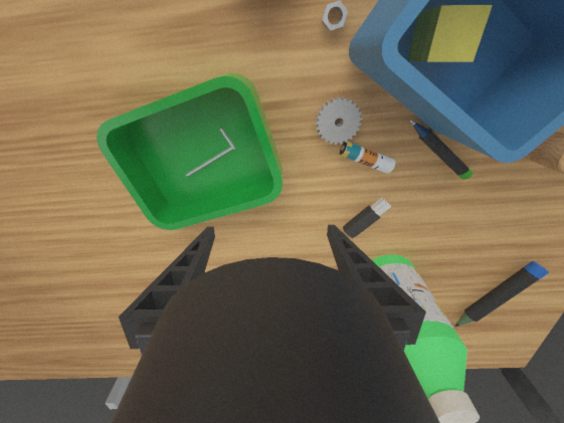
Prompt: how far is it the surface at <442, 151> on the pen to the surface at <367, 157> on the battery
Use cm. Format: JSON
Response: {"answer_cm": 6.7}

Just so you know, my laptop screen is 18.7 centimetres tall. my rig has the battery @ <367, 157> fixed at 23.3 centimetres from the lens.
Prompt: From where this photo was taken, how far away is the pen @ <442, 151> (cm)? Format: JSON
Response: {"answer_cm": 23.5}

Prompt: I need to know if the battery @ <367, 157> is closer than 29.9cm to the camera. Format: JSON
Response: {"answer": true}

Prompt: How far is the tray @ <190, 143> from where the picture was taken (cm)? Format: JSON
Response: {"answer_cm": 23.4}

